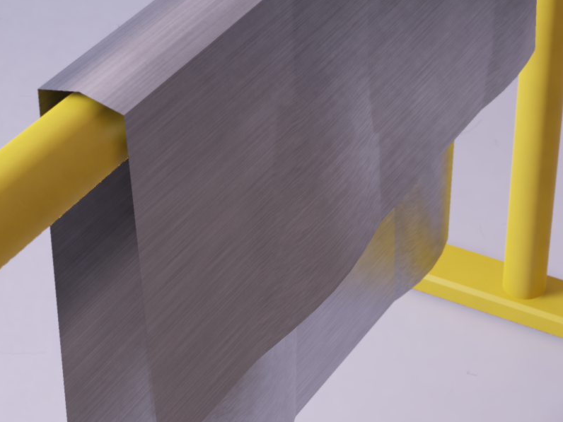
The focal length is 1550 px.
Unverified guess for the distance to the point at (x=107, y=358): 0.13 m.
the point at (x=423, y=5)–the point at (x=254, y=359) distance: 0.12 m
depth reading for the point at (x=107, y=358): 0.43 m
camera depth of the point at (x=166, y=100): 0.36 m
